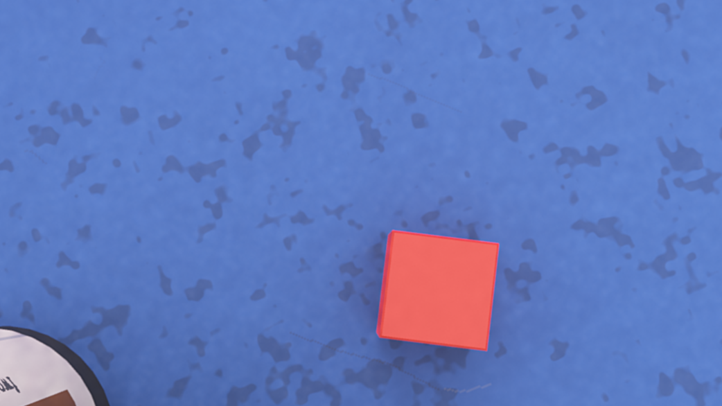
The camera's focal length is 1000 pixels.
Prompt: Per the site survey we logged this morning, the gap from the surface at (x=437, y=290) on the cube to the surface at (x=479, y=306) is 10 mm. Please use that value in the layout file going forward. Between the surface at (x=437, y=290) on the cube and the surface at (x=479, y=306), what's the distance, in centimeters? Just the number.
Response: 1

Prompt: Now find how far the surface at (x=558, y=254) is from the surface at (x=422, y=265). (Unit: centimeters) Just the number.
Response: 4.4

